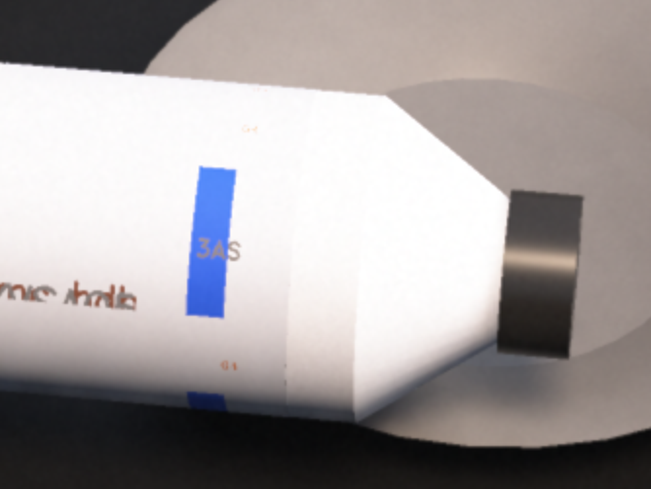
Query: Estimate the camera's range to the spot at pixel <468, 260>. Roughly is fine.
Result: 78 centimetres
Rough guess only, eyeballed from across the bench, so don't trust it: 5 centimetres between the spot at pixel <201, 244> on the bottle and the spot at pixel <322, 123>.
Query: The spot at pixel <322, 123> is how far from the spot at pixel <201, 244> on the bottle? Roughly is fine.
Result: 3 centimetres
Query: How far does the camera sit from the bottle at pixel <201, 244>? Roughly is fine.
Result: 77 centimetres
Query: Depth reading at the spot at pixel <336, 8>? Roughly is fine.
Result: 90 centimetres
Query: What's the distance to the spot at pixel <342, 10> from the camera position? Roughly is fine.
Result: 90 centimetres
